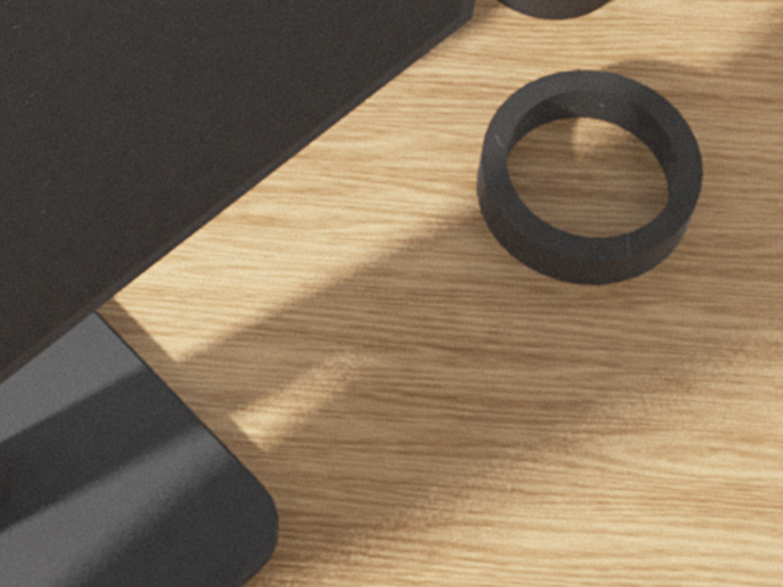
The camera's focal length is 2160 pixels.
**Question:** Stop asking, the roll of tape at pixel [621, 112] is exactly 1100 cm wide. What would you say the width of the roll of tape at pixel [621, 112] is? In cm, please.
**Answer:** Roughly 10 cm. The 1100 cm figure must have the wrong number or unit.

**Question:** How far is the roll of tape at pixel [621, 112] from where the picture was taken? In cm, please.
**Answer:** 99 cm from the camera.

